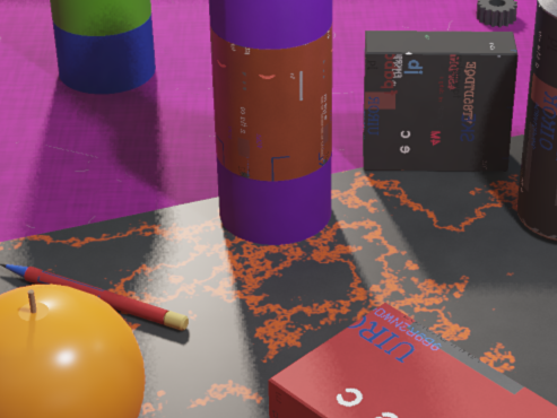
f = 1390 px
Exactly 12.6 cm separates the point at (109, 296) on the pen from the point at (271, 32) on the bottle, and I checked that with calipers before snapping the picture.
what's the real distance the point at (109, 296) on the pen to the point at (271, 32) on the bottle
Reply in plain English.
It's 12.6 cm.
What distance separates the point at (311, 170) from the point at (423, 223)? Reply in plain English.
Straight line: 6.2 cm.
